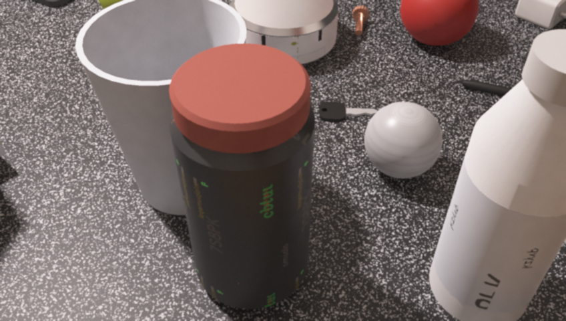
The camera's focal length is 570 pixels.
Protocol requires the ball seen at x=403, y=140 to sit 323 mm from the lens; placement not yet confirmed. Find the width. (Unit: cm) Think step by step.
Depth ≈ 34.0 cm
Endpoints: (364, 140), (442, 140)
Size in pixels = 442 - 364 = 78 px
True size = depth × size in pixels / focal length = 34.0 × 78 / 570 = 4.7 cm
